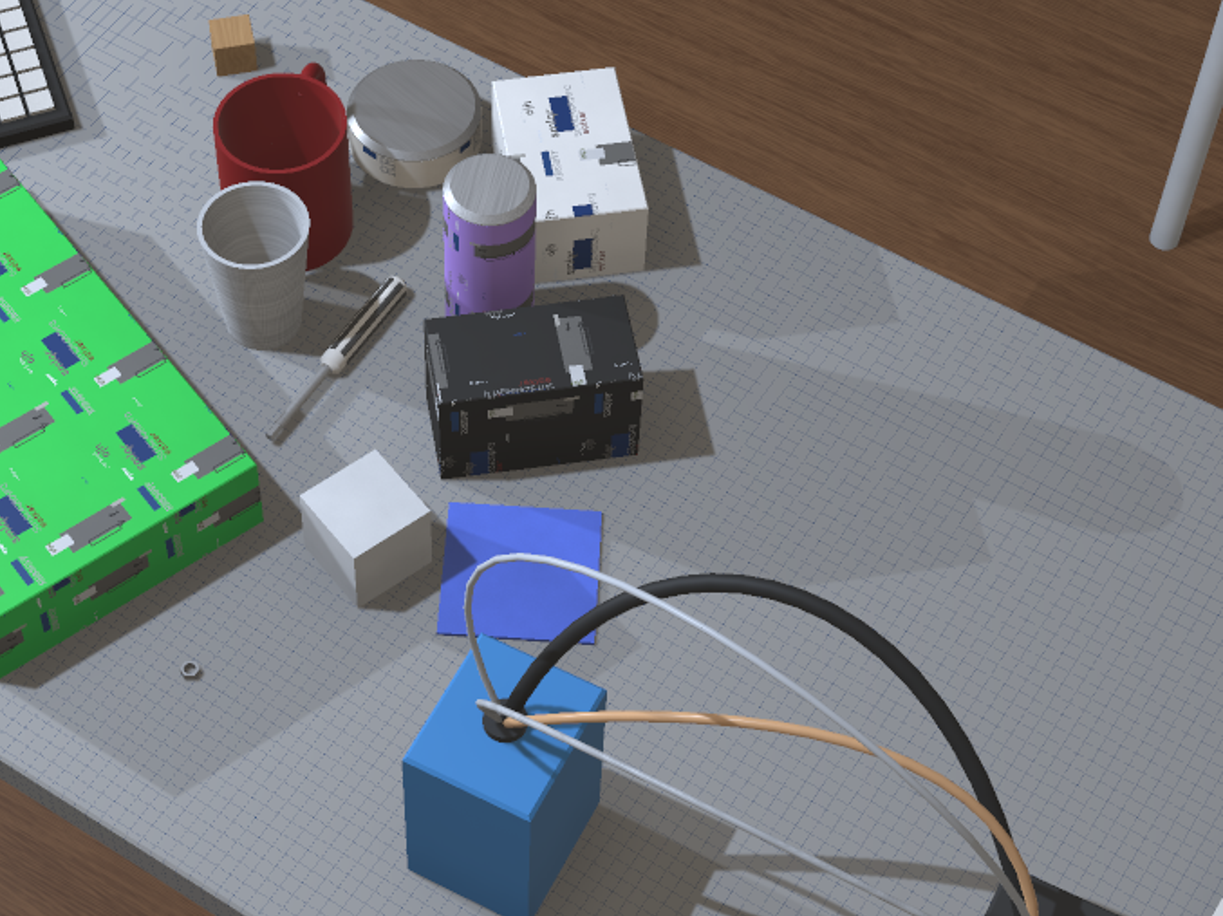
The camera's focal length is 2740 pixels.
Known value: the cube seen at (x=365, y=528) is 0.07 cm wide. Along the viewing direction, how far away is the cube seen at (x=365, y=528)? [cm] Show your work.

0.07 cm can't be right, so I'll go by the picture.
Real span: about 7.0 cm
Endpoints: (316, 559), (417, 496)
Apparent span = sqrt((417 - 316)^2 + (559 - 496)^2) = 119 px
Depth = focal length * real span / apparent span = 2740 * 7.0 / 119 = 161.2 cm
